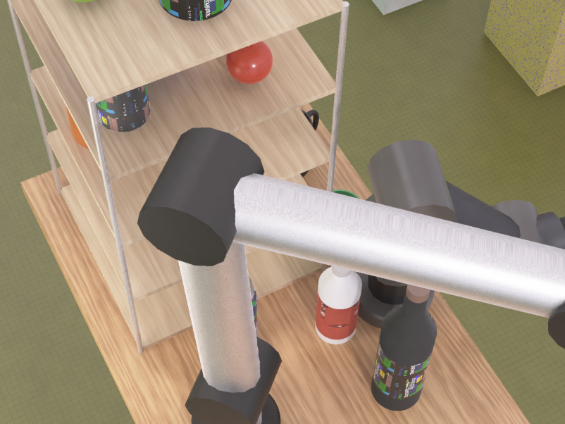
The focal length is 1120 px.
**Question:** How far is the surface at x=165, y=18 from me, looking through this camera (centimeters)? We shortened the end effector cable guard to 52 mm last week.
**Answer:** 128.5

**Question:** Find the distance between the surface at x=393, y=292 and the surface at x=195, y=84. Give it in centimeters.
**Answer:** 48

